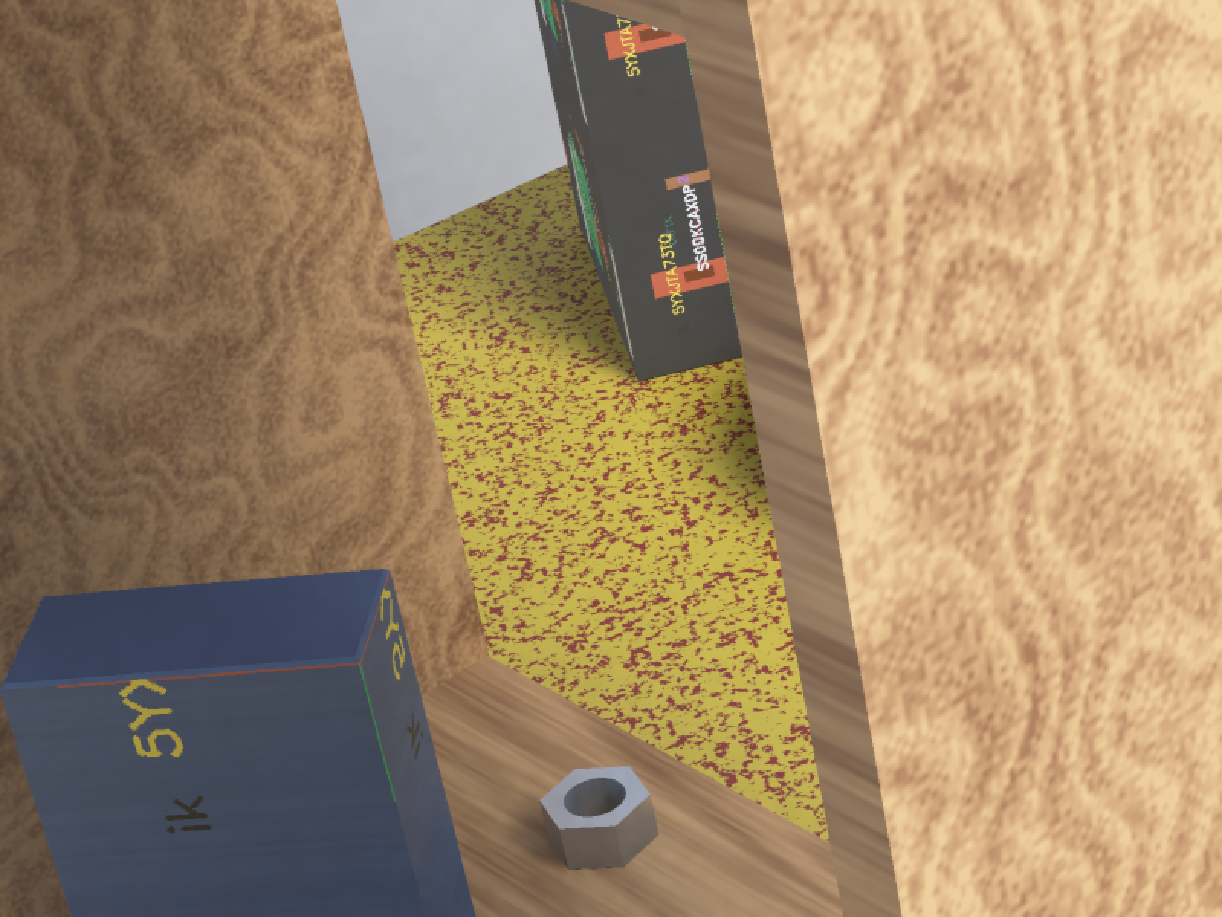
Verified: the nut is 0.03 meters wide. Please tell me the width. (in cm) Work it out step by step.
Actual size = 3.0 cm (as stated)
Answer: 3.0 cm
